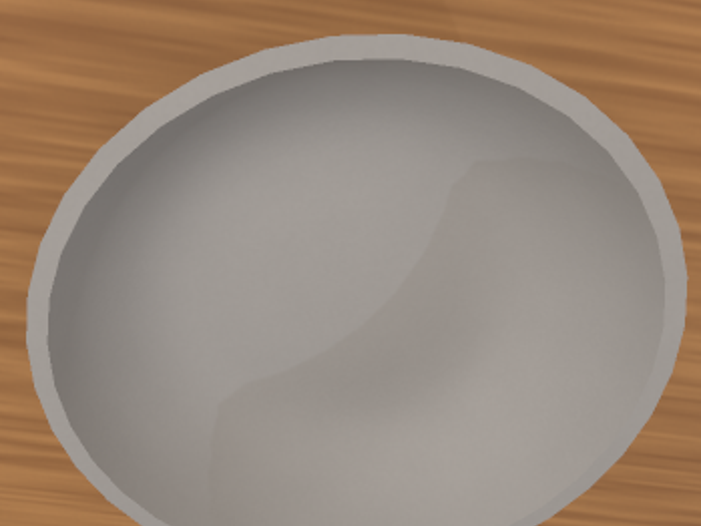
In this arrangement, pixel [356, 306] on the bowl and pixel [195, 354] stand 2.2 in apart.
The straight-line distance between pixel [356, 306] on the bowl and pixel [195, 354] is 2.2 in.
